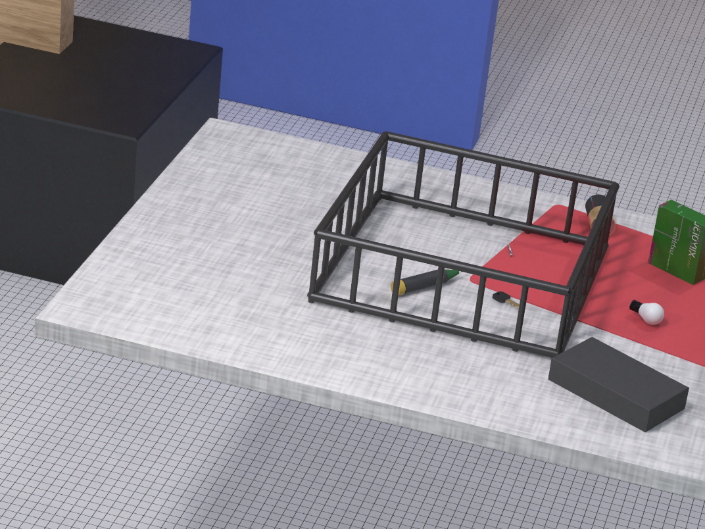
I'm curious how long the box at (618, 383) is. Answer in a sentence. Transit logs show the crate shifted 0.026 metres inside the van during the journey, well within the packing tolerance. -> It comes to about 0.15 metres.
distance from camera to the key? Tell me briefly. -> 2.68 metres.
